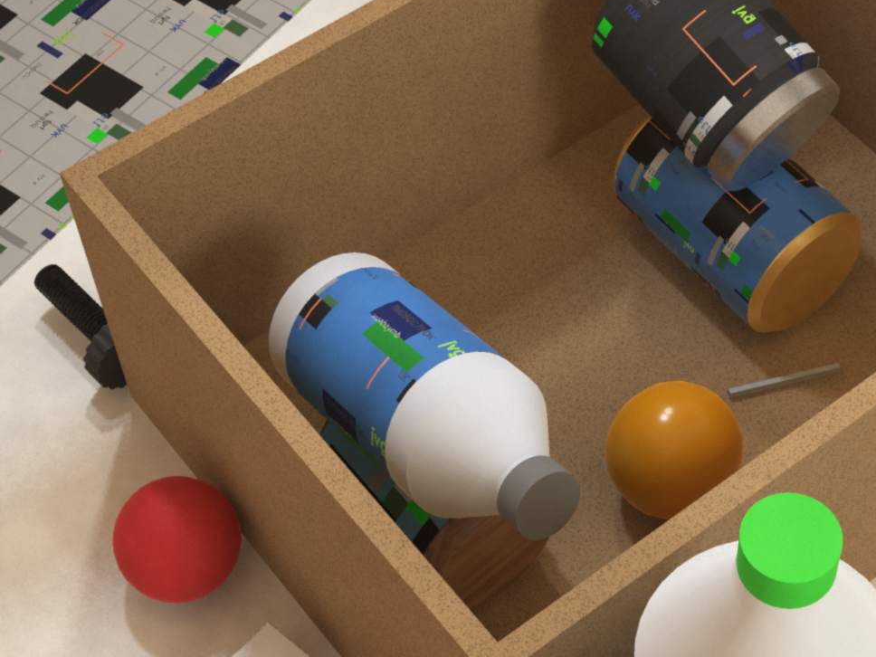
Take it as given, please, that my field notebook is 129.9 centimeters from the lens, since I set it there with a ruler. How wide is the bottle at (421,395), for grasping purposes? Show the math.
Distance ≈ 81.6 cm
Endpoints: (374, 463), (485, 343)
Span in the image = √((485 − 374)² + (463 − 343)²) = 163 px
Focal length ≈ 2040 px
Real span = distance × span in the image / focal length = 81.6 × 163 / 2040 = 6.5 cm
